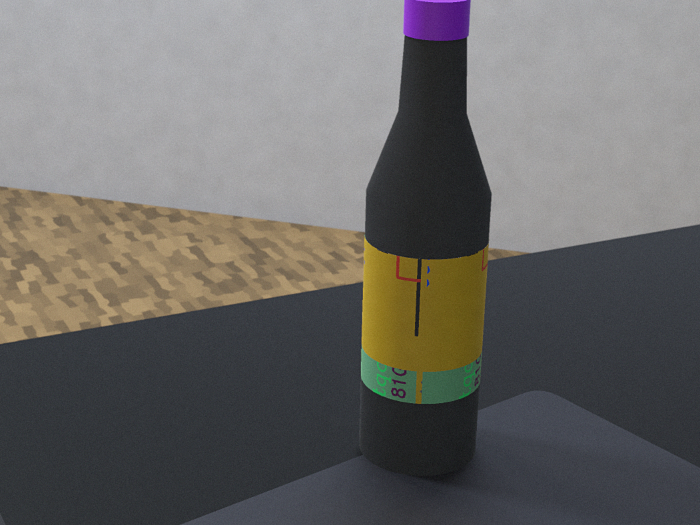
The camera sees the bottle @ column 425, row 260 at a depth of 61.8 cm.
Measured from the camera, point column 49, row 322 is 284.6 cm away.
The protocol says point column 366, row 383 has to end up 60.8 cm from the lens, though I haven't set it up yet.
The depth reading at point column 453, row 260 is 62 cm.
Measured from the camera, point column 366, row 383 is 66.1 cm away.
